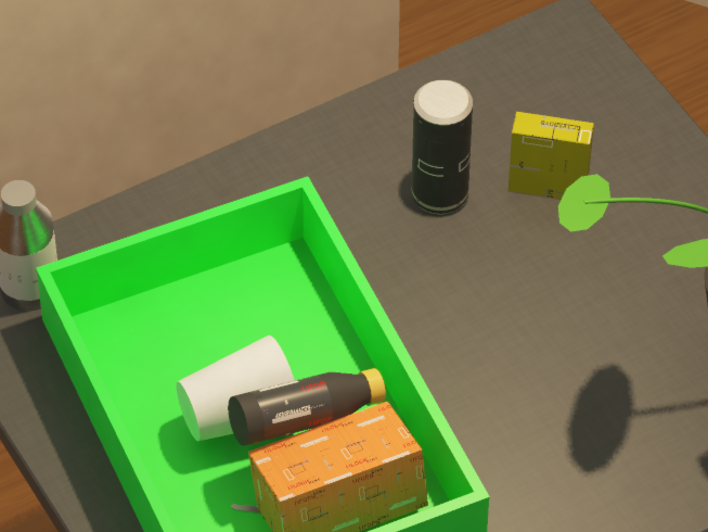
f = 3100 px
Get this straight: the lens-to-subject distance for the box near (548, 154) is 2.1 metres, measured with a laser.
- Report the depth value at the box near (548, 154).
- 2.1 metres
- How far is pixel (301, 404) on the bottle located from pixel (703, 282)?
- 0.32 metres
